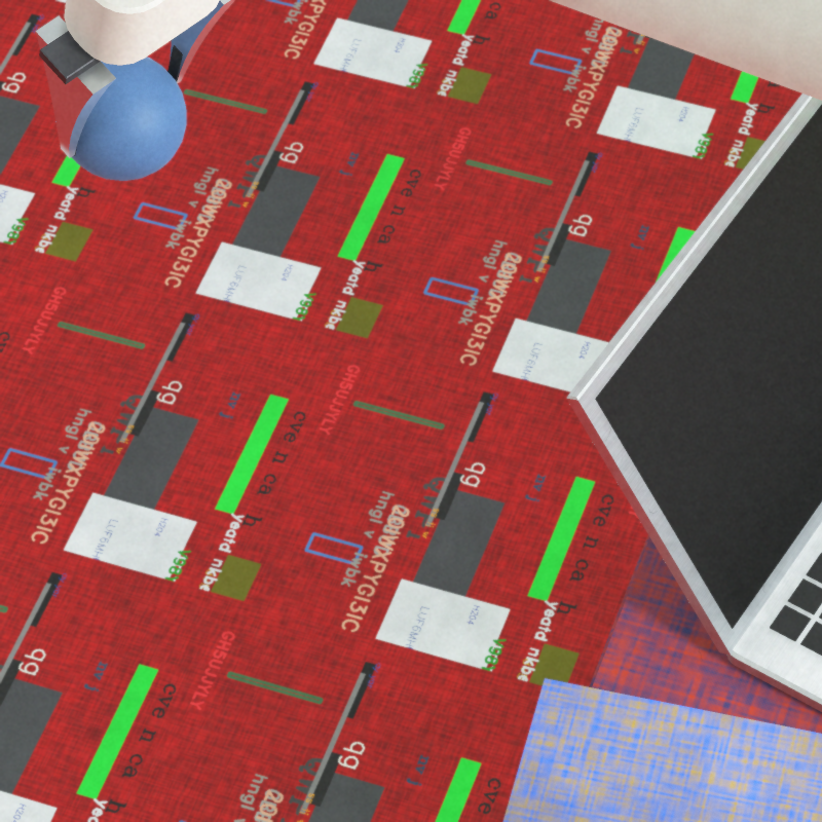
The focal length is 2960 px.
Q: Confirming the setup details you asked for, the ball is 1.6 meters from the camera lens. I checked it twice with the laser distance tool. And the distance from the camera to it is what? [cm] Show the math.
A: Depth = 160.0 cm (given)
Answer: 160.0 cm
